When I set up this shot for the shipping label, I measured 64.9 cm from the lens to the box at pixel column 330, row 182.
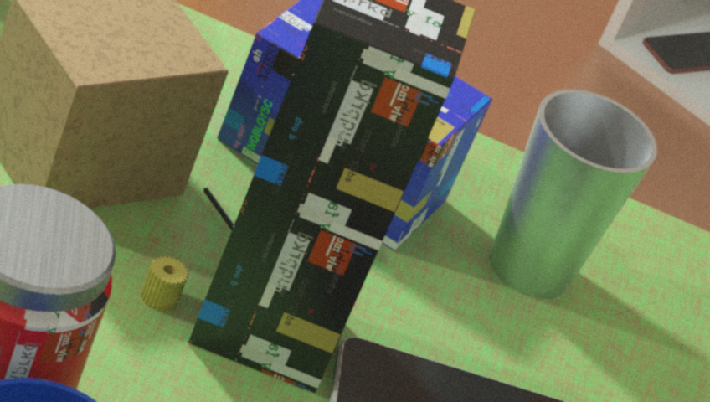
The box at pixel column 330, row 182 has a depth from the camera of 64.9 cm.
